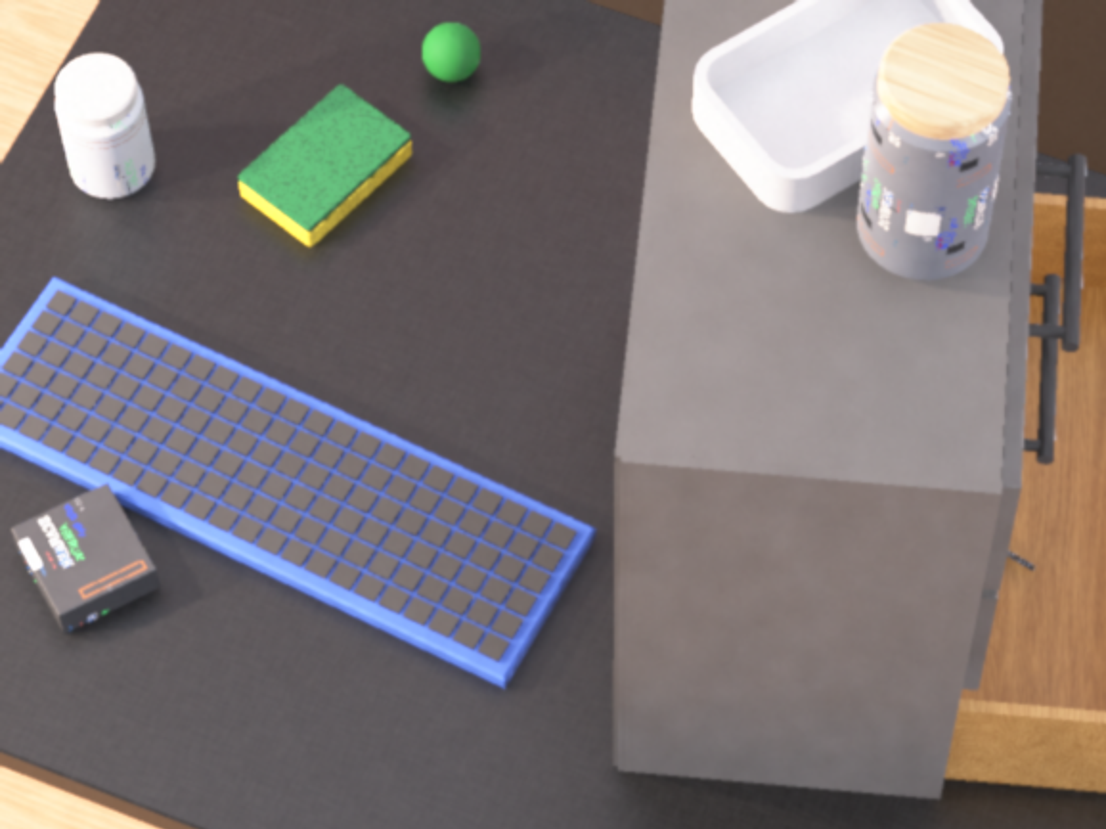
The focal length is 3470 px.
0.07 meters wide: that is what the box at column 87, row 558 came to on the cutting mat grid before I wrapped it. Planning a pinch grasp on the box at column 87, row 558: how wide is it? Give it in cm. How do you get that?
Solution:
True size = 7.0 cm, as given
Answer: 7.0 cm
